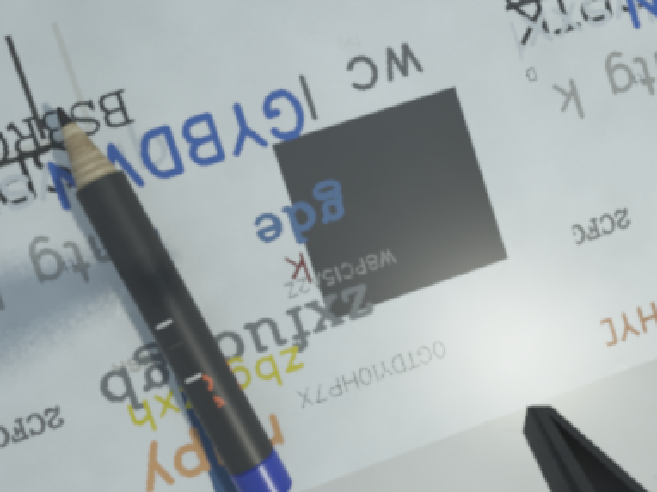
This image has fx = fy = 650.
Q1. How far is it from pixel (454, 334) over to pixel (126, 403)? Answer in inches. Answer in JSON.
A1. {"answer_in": 4.5}

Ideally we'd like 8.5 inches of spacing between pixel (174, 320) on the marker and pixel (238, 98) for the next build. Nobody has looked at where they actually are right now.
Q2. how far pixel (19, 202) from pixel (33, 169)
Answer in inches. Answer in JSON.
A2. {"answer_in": 0.5}

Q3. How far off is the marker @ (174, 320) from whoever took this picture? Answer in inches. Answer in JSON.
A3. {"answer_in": 7.8}

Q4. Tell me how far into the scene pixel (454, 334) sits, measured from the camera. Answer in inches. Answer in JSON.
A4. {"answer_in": 9}

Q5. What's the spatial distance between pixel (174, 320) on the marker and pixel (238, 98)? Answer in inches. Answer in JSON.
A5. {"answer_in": 3}

